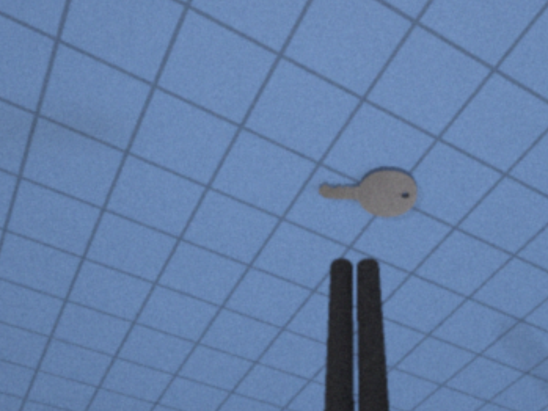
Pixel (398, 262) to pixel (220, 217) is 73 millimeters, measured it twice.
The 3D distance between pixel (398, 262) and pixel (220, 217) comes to 73 millimeters.
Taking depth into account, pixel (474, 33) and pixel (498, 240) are 88 millimeters apart.
